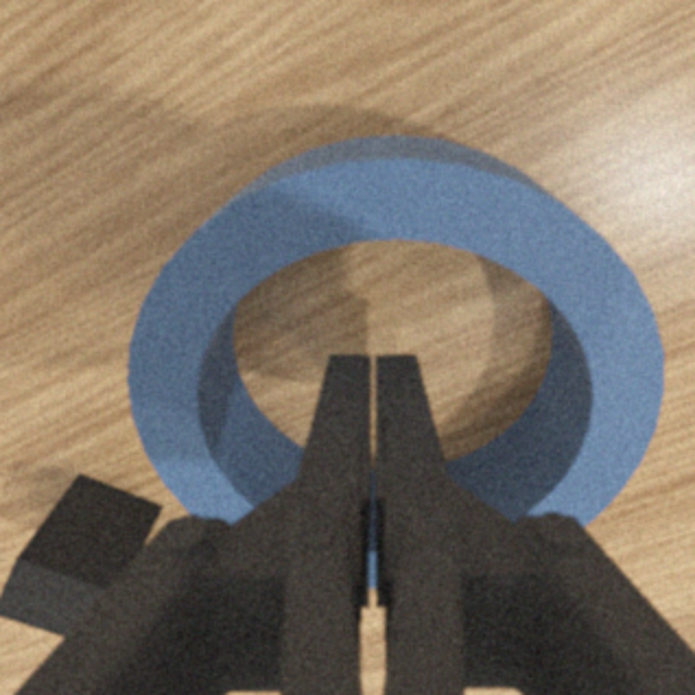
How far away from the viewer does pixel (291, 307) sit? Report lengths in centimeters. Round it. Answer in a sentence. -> I'd say 11 cm.
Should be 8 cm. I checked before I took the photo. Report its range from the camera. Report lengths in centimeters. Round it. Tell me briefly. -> 8 cm, as you mentioned.
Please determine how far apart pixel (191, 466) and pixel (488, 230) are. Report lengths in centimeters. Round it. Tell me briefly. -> 6 cm
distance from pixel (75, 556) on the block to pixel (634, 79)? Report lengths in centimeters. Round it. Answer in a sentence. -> I get 12 cm.
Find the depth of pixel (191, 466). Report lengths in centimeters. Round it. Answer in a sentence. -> That's 8 cm.
